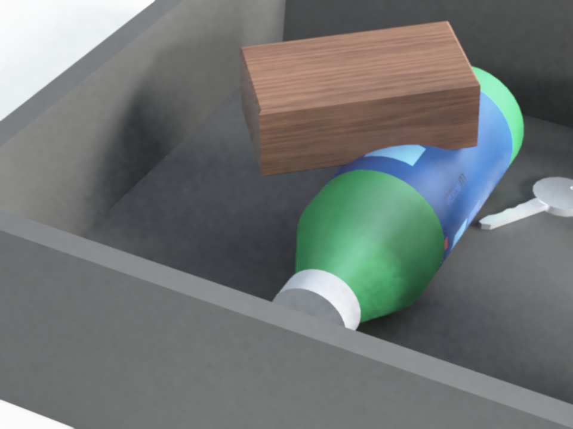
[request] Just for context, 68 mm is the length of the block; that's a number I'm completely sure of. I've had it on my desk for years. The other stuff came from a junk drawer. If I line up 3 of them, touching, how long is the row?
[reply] 204 mm.
